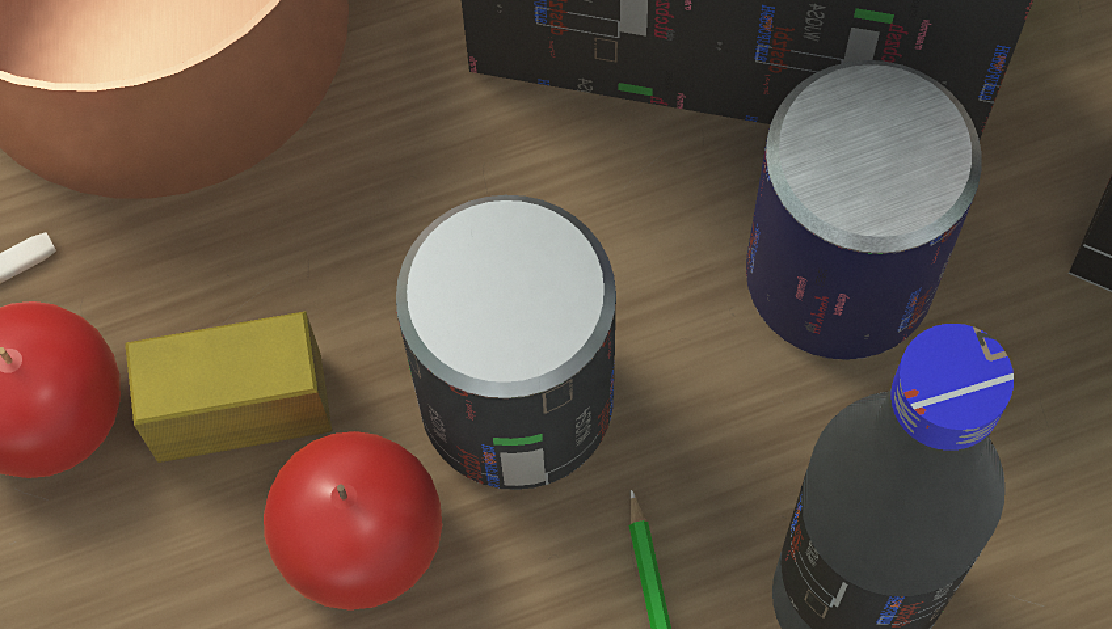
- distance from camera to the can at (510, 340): 27 inches
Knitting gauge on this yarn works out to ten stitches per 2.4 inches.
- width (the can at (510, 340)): 3 inches
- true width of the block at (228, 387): 3 inches
